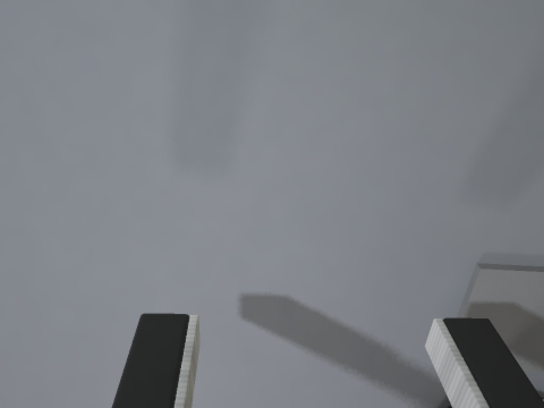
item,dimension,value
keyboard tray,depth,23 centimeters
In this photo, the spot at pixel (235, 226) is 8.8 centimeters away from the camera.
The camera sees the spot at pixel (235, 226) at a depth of 8.8 centimeters.
